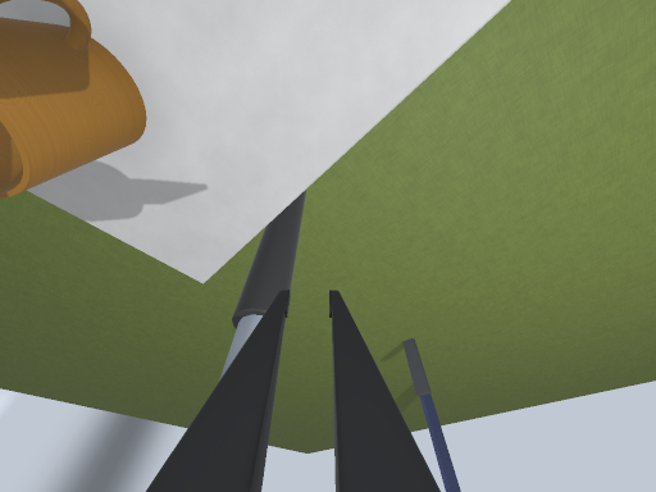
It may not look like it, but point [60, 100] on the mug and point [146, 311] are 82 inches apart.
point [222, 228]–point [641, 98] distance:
61 inches
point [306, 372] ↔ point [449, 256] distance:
74 inches
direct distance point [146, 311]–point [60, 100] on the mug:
82 inches
